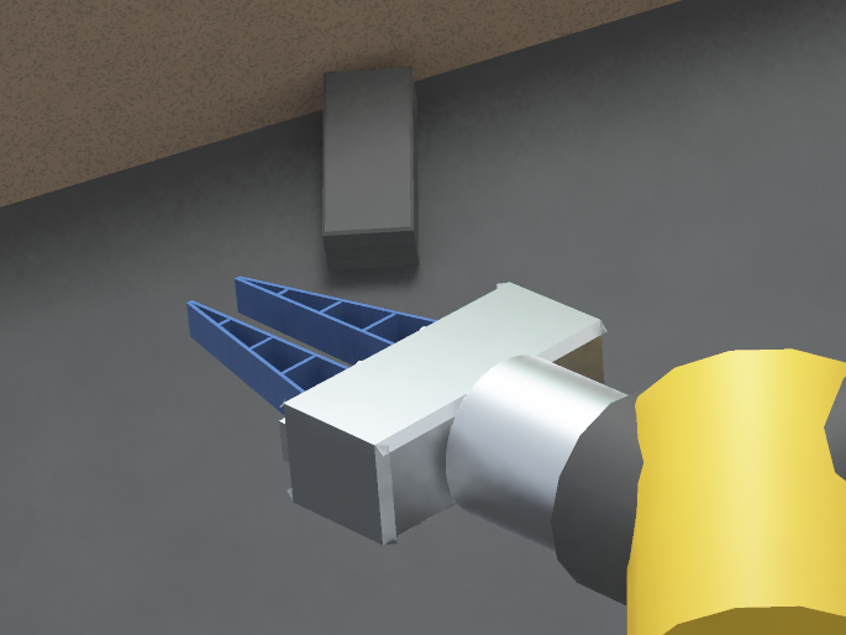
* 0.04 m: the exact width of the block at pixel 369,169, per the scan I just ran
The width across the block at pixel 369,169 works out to 0.04 m.
